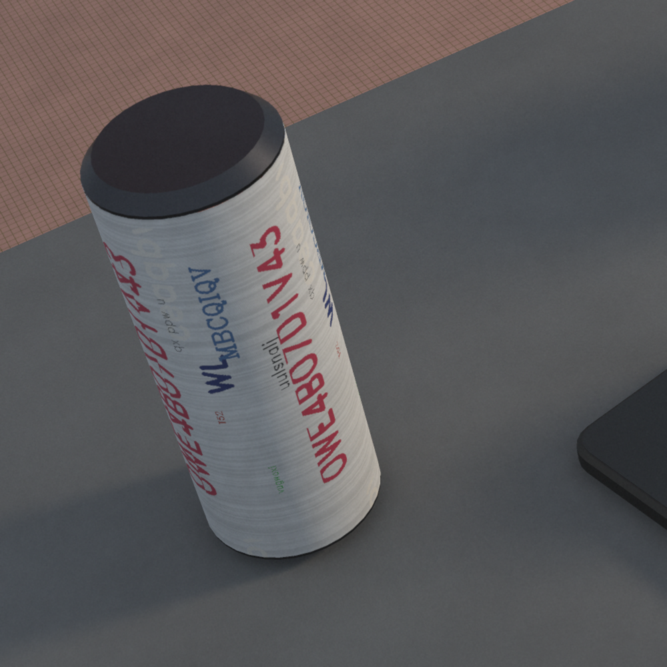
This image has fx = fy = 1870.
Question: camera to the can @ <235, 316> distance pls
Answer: approx. 0.474 metres

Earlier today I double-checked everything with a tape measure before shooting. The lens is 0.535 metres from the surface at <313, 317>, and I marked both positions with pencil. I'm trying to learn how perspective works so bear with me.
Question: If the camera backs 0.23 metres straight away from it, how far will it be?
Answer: 0.765 metres

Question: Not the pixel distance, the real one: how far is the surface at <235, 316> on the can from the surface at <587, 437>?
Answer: approx. 0.133 metres

